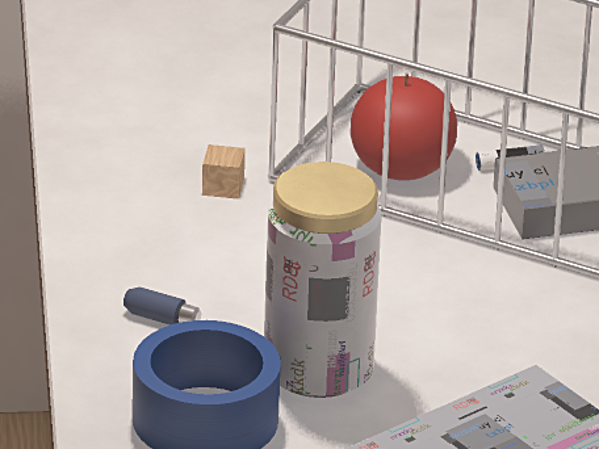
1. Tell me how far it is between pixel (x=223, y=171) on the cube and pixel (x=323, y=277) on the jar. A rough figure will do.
0.3 meters
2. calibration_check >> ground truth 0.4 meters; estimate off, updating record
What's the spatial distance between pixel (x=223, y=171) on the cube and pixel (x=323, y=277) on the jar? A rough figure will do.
0.4 meters
